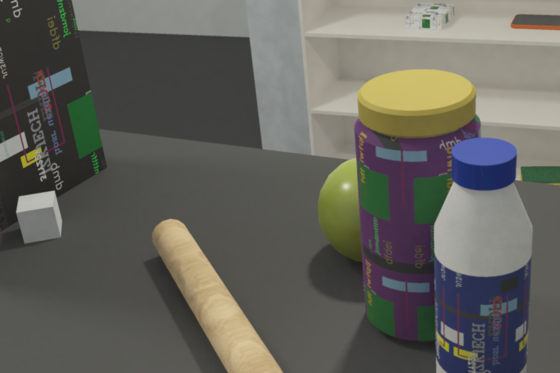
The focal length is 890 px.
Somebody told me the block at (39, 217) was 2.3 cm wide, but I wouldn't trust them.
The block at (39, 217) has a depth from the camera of 63.4 cm.
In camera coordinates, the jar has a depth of 45.3 cm.
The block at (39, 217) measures 2.9 cm across.
